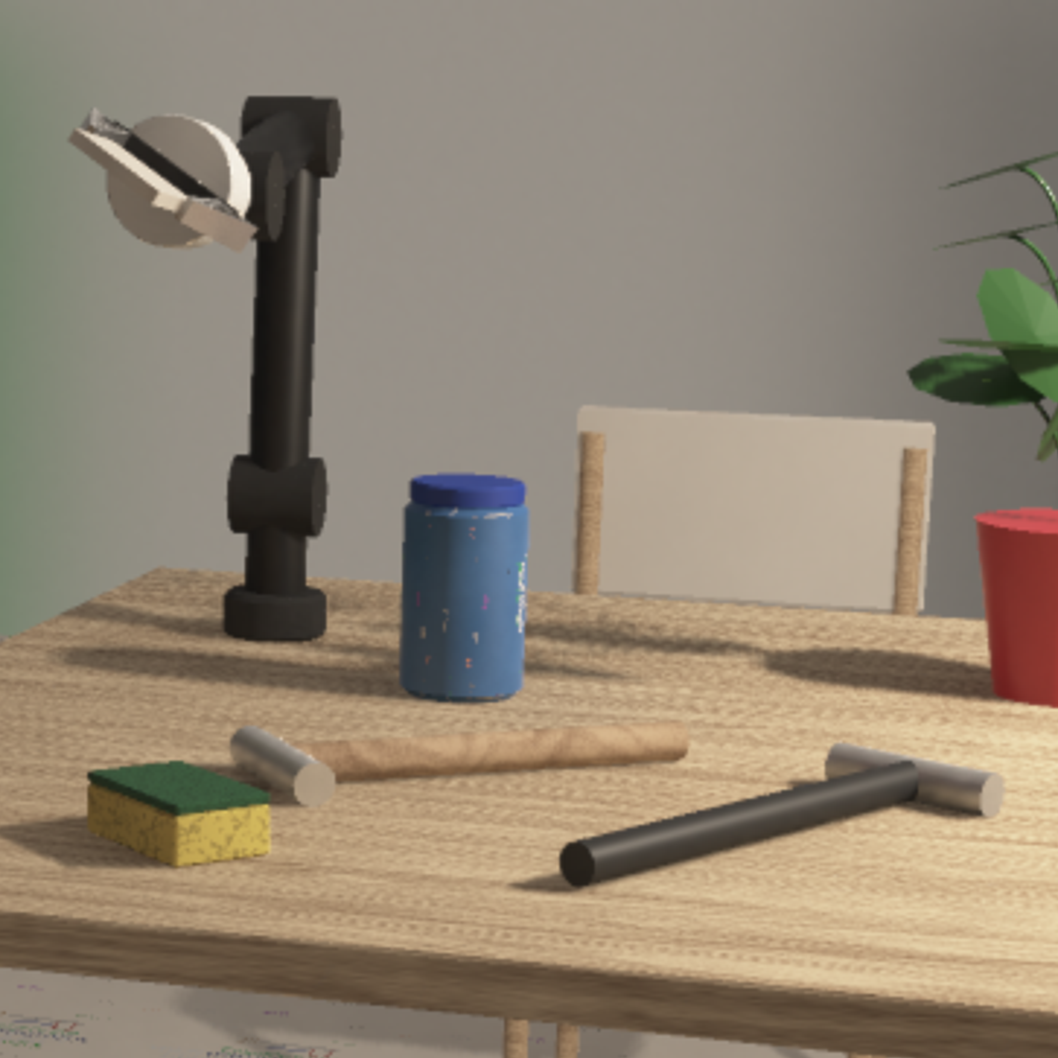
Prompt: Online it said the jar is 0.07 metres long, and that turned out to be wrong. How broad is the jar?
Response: 0.08 metres

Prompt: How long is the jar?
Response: 0.16 metres

